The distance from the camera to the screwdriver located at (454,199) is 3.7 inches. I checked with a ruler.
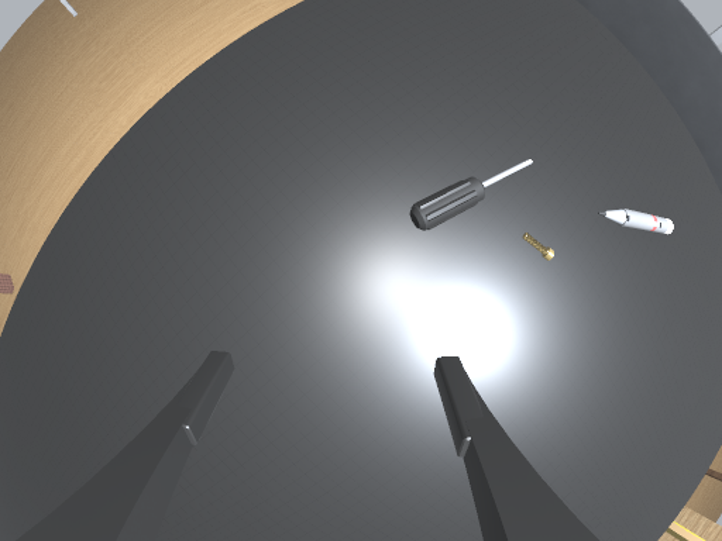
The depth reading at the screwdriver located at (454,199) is 3.7 inches.
